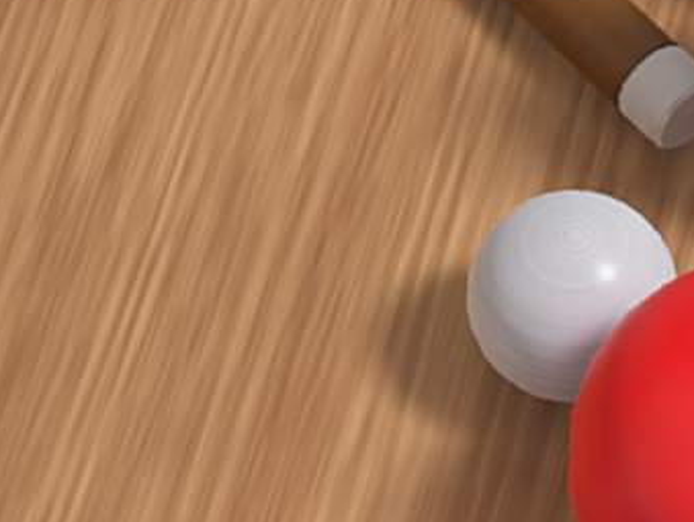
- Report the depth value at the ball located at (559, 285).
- 88.4 centimeters
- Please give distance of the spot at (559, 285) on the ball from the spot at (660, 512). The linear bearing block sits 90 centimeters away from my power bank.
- 6.8 centimeters
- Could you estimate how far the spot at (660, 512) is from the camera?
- 83.2 centimeters
